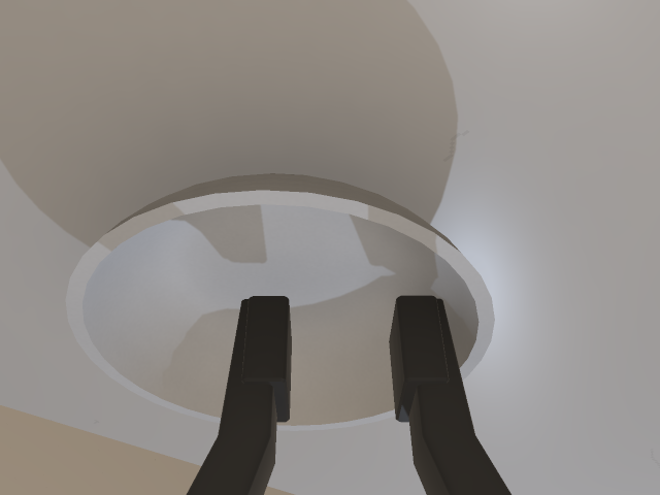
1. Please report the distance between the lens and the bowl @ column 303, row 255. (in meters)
Along the camera's viewing axis, the bowl @ column 303, row 255 is 0.132 metres out.
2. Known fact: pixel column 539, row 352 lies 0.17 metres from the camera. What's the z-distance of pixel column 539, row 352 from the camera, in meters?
Pixel column 539, row 352 sits 0.17 metres from the camera.
